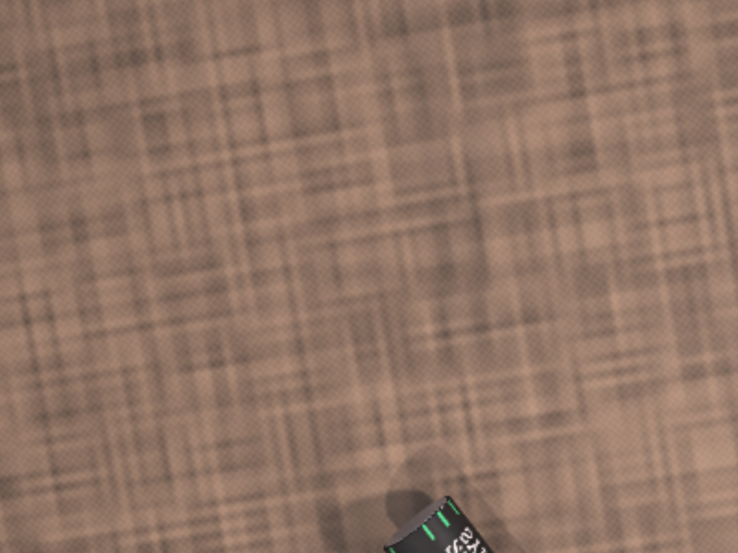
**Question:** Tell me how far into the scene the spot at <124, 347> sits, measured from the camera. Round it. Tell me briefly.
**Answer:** The camera is separated from the spot at <124, 347> by 22 cm.

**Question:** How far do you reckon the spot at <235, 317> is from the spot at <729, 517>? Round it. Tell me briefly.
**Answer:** Going straight from the spot at <235, 317> to the spot at <729, 517> covers 14 cm.

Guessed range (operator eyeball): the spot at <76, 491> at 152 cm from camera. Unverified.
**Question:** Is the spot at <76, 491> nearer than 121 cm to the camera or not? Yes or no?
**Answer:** Yes

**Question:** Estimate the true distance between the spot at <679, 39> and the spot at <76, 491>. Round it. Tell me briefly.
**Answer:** Straight-line distance, the spot at <679, 39> to the spot at <76, 491>: 20 cm.

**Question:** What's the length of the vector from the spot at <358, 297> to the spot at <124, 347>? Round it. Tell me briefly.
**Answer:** Measured in 3D, the distance from the spot at <358, 297> to the spot at <124, 347> is 6 cm.

